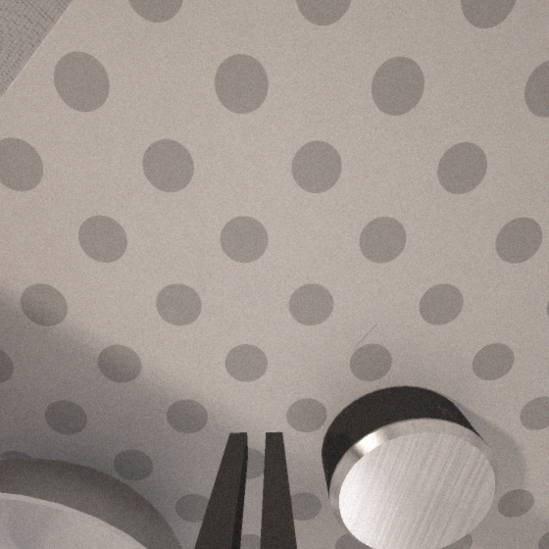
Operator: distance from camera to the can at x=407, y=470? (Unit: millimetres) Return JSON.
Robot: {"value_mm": 169}
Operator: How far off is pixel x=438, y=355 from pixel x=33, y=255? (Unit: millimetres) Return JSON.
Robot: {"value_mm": 212}
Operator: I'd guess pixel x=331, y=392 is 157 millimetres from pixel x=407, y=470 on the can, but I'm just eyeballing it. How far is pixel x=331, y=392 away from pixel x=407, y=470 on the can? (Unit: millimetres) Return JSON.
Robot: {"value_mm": 50}
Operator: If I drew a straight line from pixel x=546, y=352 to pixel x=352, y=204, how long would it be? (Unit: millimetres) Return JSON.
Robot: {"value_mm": 137}
